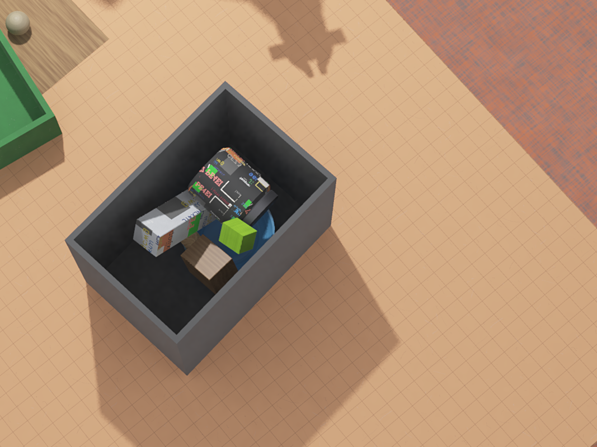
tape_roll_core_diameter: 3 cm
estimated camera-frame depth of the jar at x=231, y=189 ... 195 cm
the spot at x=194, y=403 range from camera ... 205 cm
